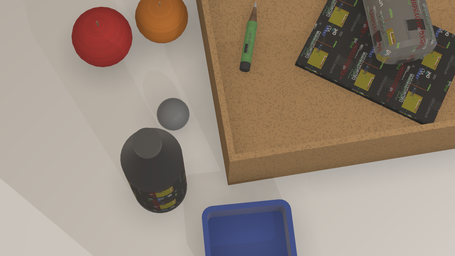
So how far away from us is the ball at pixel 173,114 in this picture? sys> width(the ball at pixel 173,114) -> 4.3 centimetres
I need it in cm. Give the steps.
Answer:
True size = 4.3 cm (given)
Opposite edges: (156, 114), (189, 114)
Size in pixels = 189 − 156 = 33 px
Focal length ≈ 770 px
Distance from the camera = focal length × true size / size in pixels = 770 × 4.3 / 33 = 100.3 cm
